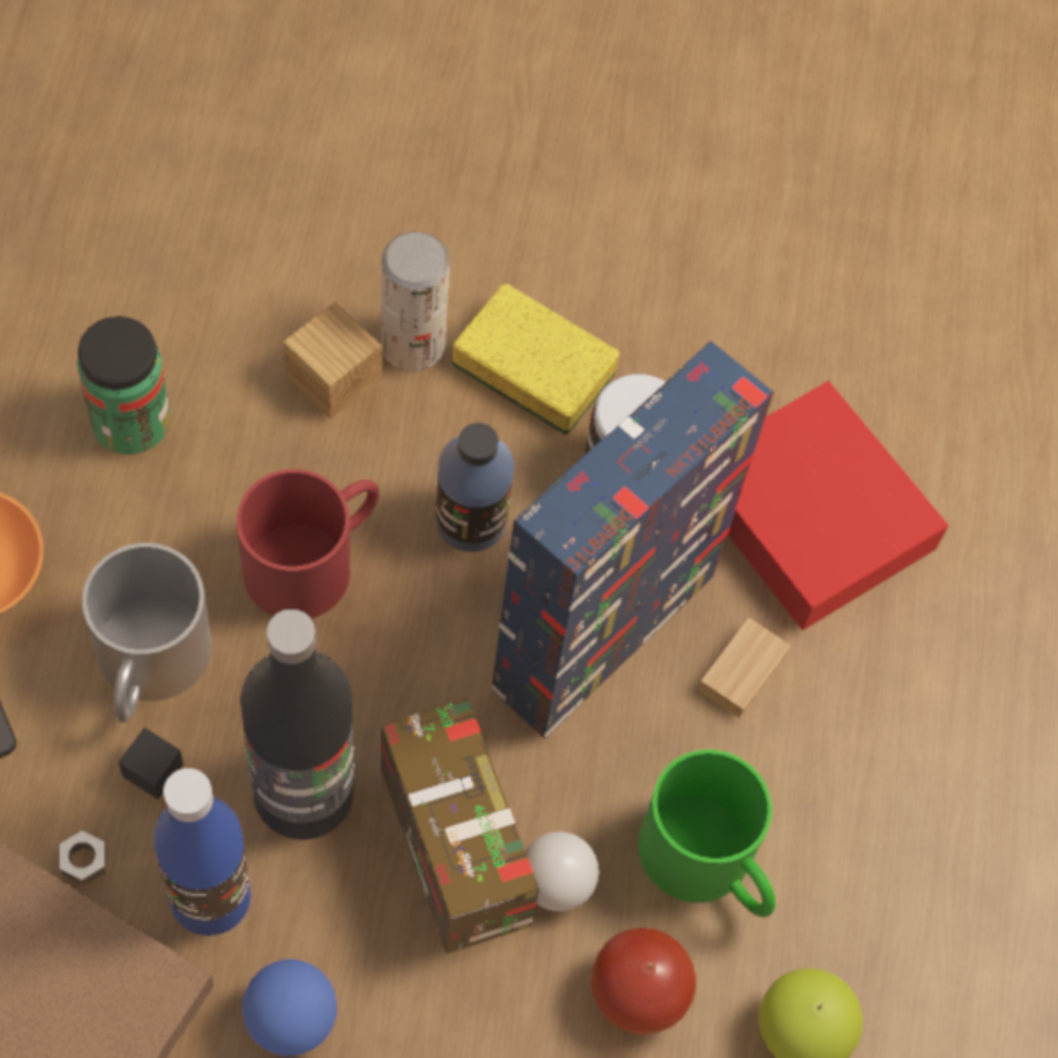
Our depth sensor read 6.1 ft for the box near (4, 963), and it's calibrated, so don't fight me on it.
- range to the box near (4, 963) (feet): 6.1
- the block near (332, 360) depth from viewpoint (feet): 6.8
